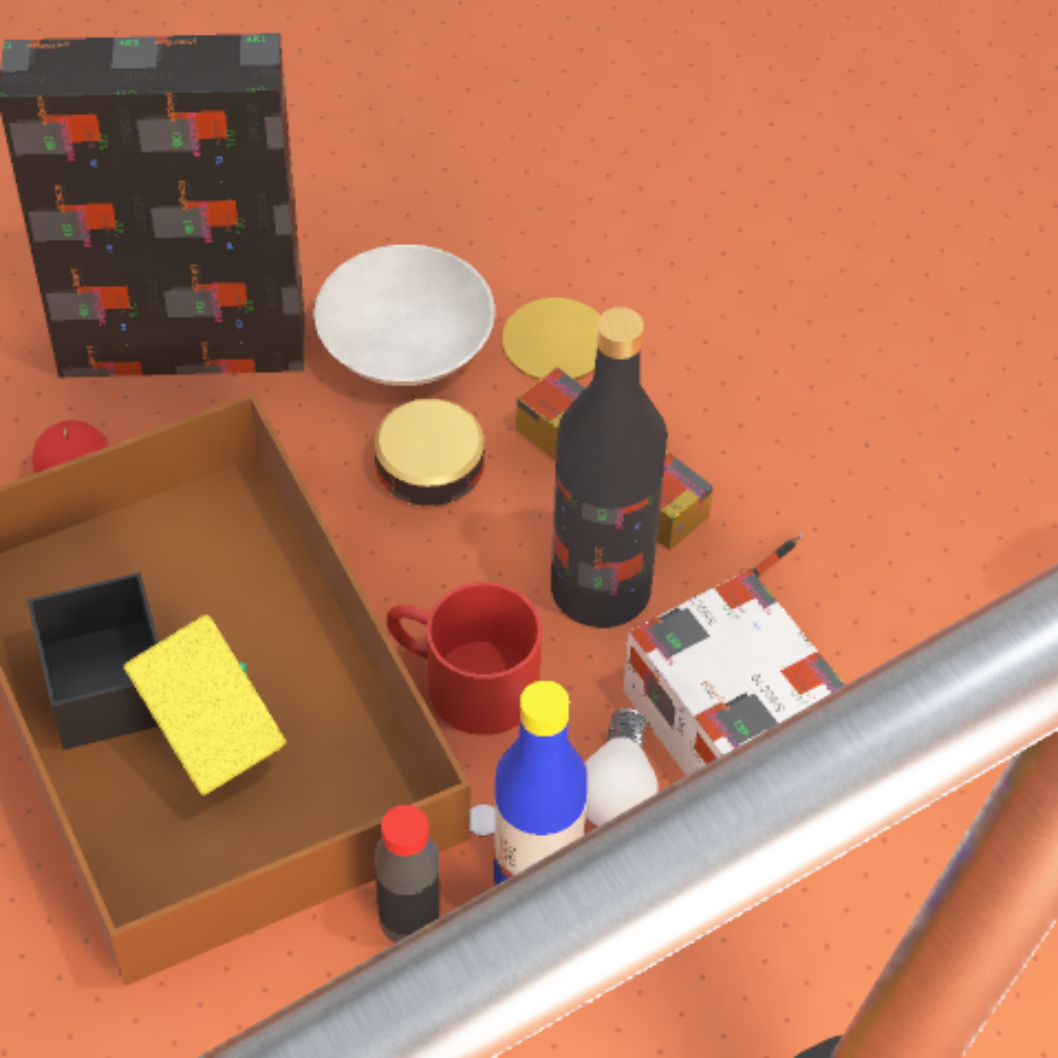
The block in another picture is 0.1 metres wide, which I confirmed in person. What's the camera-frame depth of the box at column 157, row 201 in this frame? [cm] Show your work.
Actual size ≈ 20.1 cm
Opposite edges: (22, 210), (293, 200)
Size in the image = √((293 − 22)² + (210 − 200)²) = 271 px
Focal length ≈ 2410 px
Depth = focal length × actual size ÷ size in the image = 2410 × 20.1 ÷ 271 = 178.7 cm
